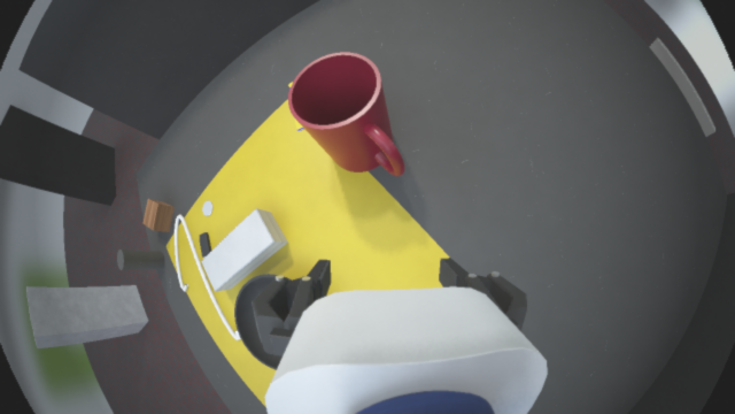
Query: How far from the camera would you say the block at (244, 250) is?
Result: 24 cm
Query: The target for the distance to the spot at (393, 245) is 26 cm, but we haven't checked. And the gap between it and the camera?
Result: 24.5 cm
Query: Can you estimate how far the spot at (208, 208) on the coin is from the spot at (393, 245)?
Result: 25.9 cm
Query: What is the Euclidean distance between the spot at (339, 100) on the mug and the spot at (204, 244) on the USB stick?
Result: 25.7 cm
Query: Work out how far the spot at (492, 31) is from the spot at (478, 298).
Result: 38.3 cm
